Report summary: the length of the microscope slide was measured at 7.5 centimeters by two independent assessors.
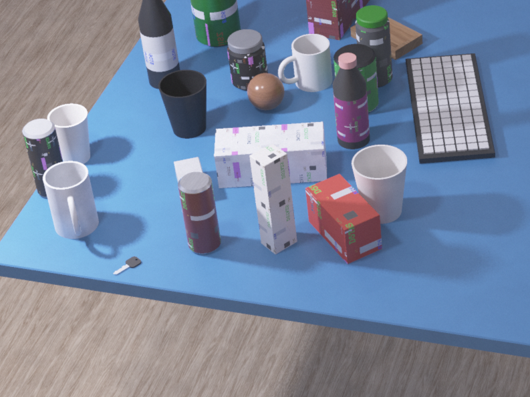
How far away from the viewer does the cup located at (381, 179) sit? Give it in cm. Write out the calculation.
True span ≈ 11.4 cm
Edges: (379, 145), (379, 214)
Apparent span = 214 - 145 = 69 px
Focal length ≈ 1540 px
Depth = focal length · true span / apparent span = 1540 · 11.4 / 69 = 254.4 cm
